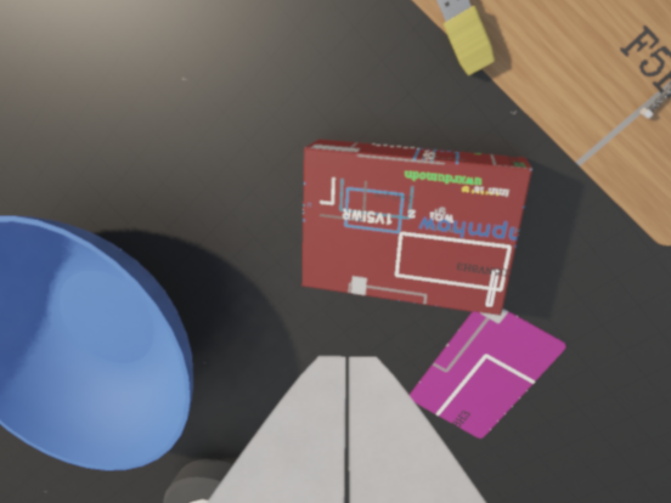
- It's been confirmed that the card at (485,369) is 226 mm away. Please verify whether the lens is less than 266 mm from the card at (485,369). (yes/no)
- Yes
